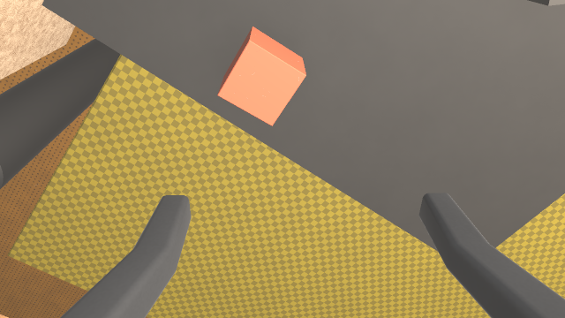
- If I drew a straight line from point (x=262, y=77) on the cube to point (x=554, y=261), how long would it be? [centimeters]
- 50.8 cm.
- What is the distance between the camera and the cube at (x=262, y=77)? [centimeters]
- 36.8 cm.
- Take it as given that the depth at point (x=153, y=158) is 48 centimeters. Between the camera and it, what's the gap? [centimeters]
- 48 cm.
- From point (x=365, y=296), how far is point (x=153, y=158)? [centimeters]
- 37.2 cm.
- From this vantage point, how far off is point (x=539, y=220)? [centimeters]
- 53.7 cm.
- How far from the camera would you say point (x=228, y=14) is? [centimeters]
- 40 cm.
